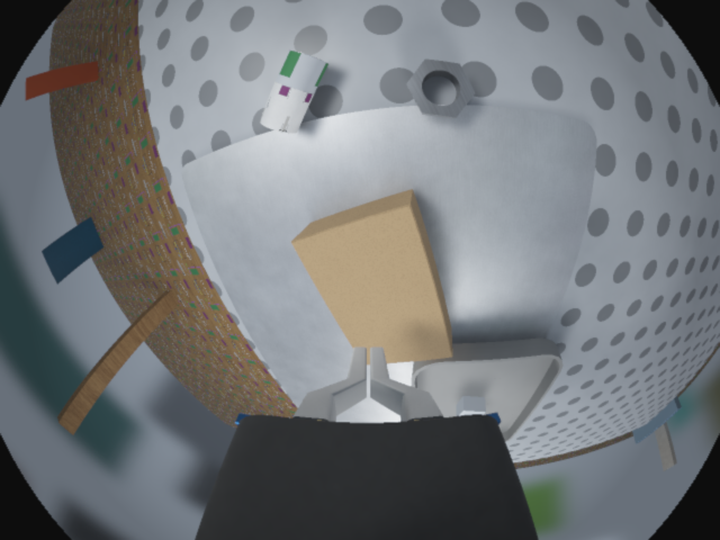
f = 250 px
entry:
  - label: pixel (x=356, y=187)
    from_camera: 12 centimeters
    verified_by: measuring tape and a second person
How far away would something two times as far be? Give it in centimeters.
24 centimeters
